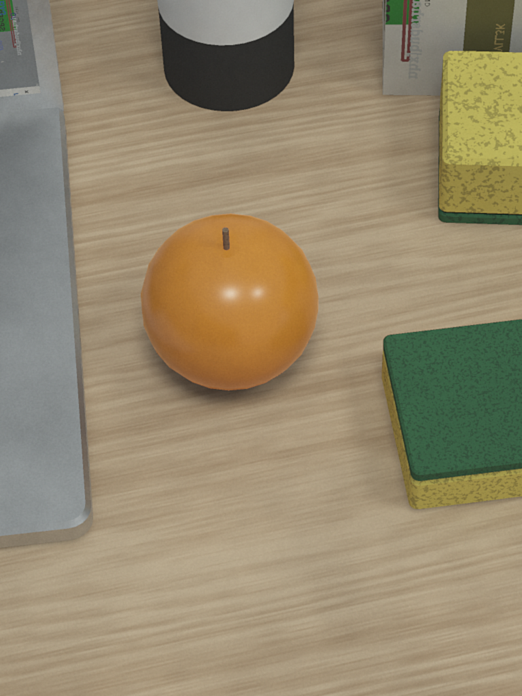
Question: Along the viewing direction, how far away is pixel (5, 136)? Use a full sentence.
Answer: Pixel (5, 136) sits 0.807 metres from the camera.

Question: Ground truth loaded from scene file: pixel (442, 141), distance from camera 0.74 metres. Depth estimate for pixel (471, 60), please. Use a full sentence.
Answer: The distance from the camera to pixel (471, 60) is 0.765 metres.

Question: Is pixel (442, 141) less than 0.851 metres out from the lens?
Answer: Yes.

